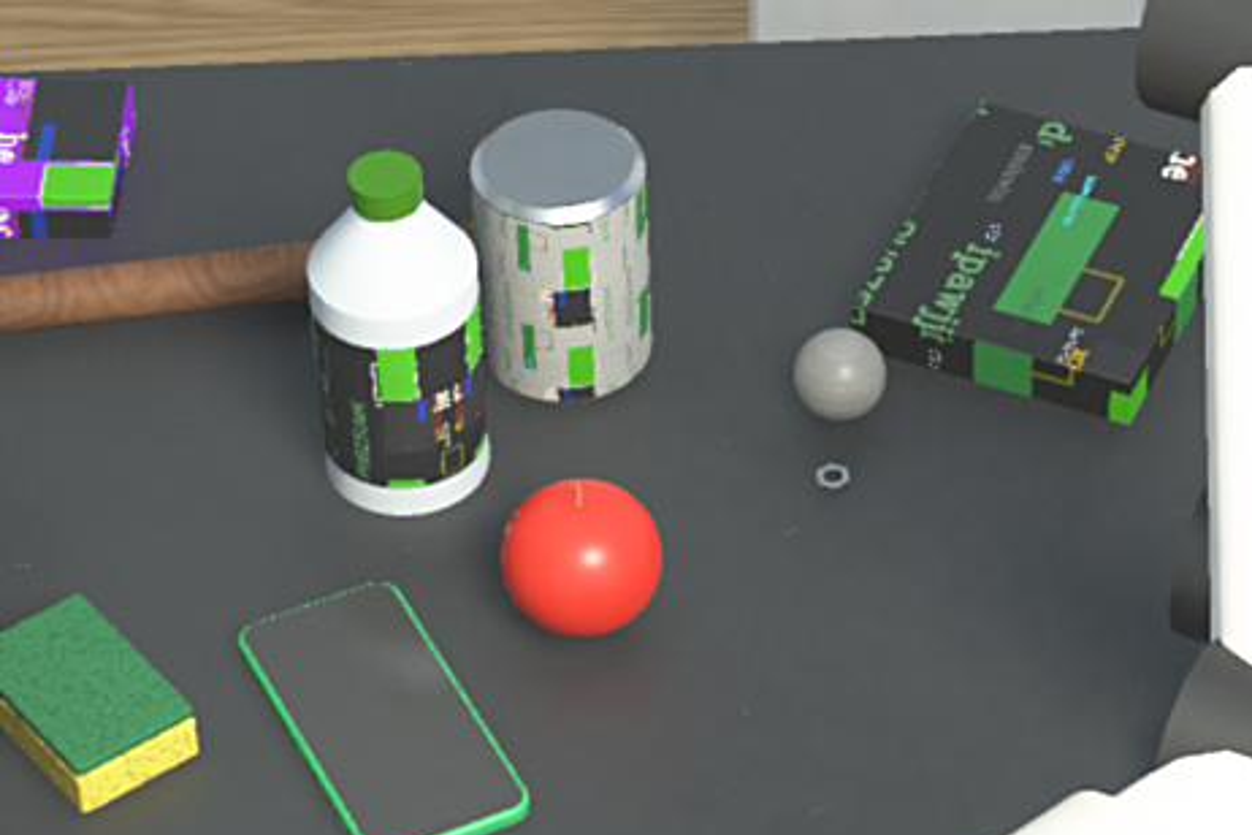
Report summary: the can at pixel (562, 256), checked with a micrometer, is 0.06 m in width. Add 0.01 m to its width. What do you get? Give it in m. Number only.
0.07
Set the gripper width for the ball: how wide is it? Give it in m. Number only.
0.03
